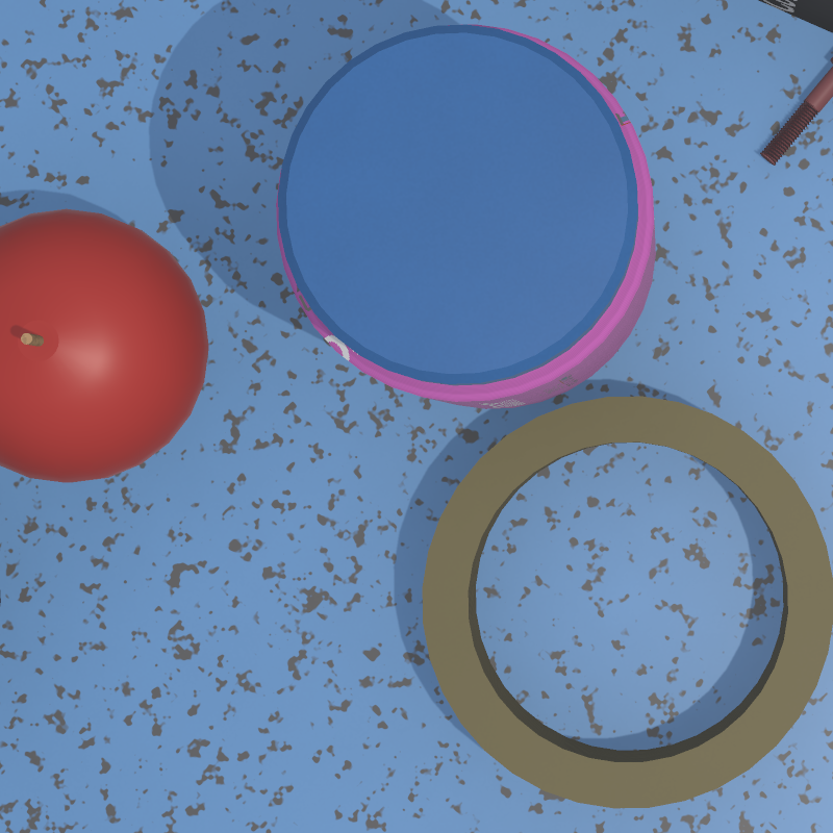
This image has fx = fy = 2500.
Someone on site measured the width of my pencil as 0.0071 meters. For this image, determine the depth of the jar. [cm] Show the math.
True size ≈ 7.8 cm
Opposite edges: (277, 225), (653, 209)
Size in the image = √((653 − 277)² + (225 − 209)²) = 376 px
Distance from the camera = focal length × true size ÷ size in the image = 2500 × 7.8 ÷ 376 = 51.9 cm
